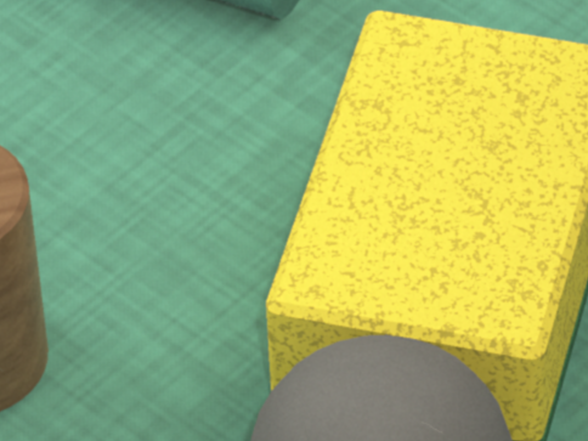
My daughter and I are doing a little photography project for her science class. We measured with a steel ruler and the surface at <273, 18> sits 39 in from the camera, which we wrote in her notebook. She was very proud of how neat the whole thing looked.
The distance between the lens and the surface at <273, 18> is 39 in.
